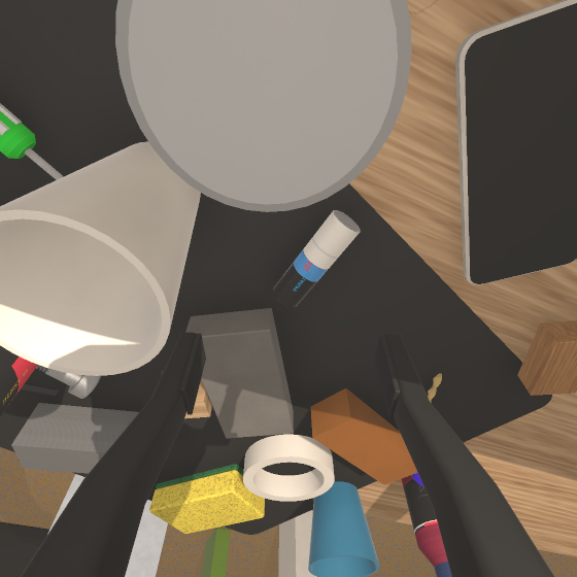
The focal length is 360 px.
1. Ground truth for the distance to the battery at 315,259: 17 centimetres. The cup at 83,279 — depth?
The cup at 83,279 is at a depth of 13.2 centimetres.
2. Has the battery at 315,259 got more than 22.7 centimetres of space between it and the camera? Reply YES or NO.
NO.
